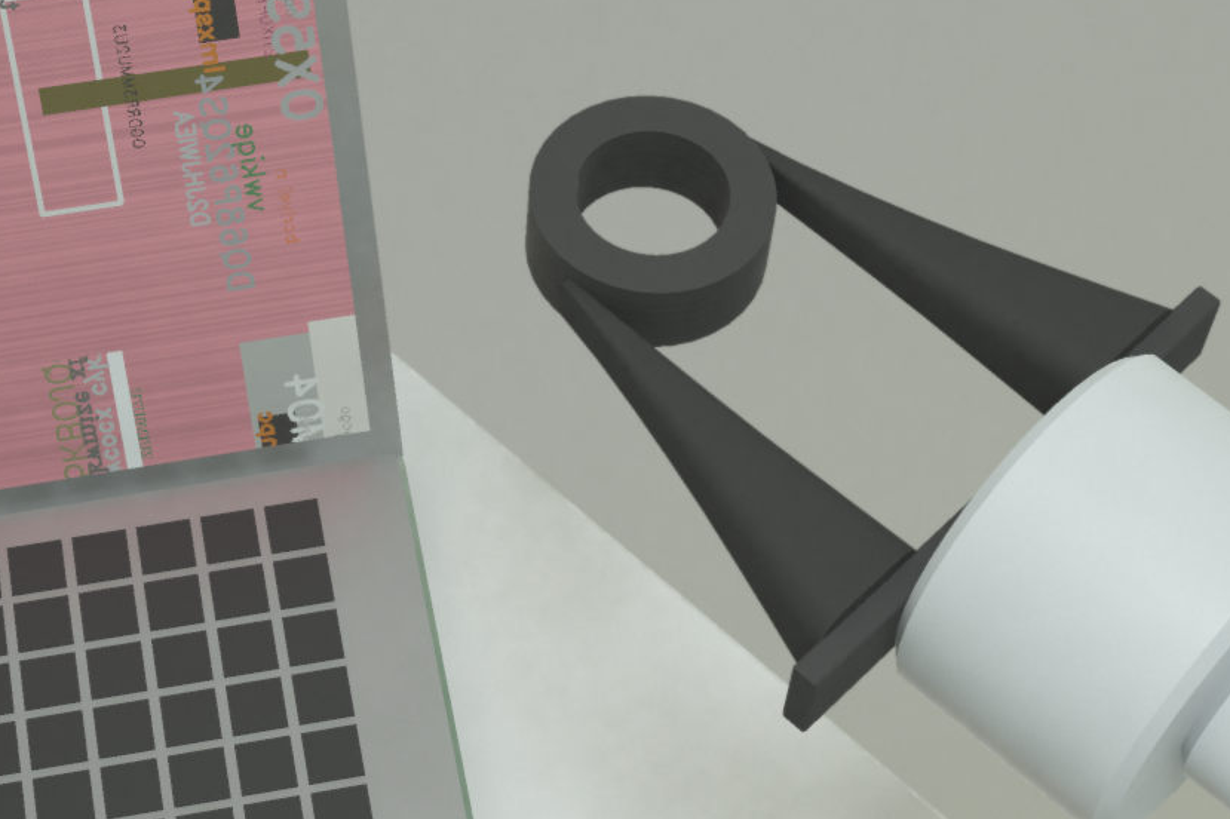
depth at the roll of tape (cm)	64.3
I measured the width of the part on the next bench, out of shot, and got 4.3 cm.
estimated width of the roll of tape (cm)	5
